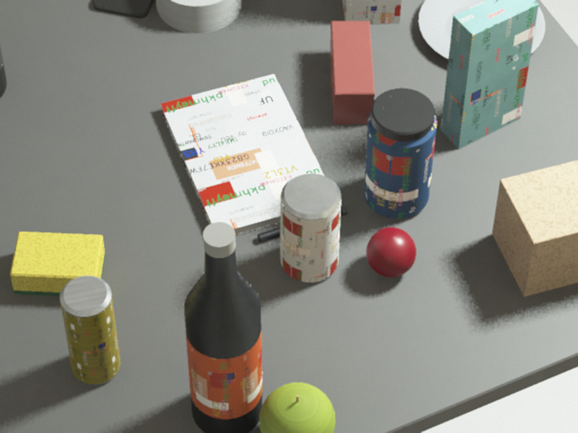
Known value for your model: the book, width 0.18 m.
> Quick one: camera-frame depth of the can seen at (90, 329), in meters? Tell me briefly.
The camera is 2.1 m from the can seen at (90, 329).
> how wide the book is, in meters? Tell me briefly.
The answer is 0.18 m.
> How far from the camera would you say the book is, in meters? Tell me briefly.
The depth is 2.43 m.
